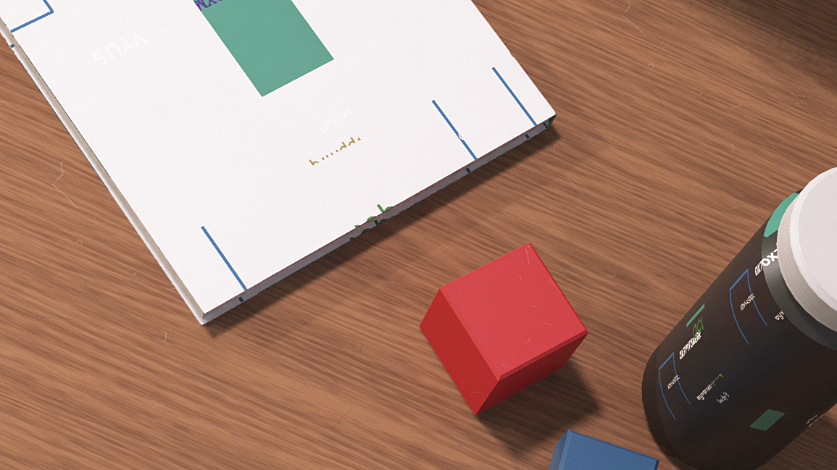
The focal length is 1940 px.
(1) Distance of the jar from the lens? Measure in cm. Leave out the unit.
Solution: 60.6
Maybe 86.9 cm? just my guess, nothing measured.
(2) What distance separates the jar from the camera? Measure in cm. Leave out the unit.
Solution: 60.6
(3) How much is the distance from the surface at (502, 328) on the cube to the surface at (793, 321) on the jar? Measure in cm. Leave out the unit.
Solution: 12.1
